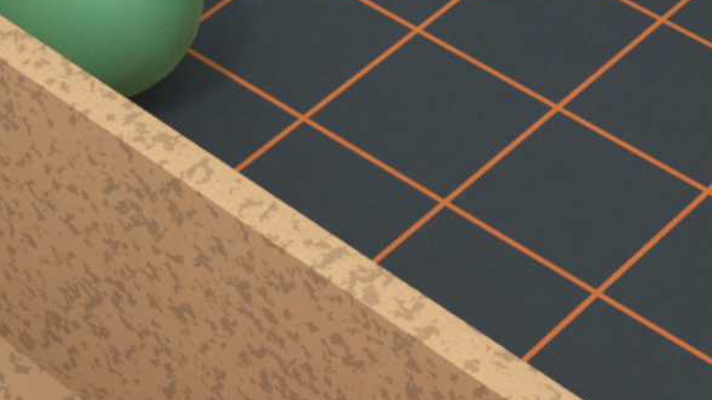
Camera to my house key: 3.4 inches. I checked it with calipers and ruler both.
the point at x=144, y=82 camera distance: 19.3 inches
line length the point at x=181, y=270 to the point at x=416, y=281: 3.3 inches
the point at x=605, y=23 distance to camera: 20.7 inches
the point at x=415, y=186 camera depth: 19.3 inches
